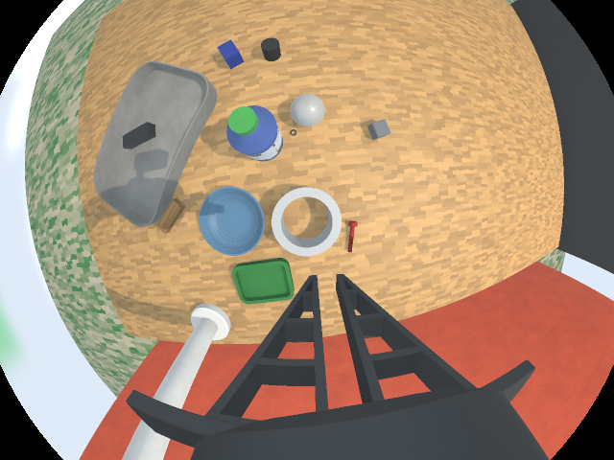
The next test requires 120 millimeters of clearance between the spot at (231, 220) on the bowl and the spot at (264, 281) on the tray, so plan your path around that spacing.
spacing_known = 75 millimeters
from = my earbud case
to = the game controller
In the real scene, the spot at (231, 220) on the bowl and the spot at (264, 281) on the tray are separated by 125 millimeters, point to point.
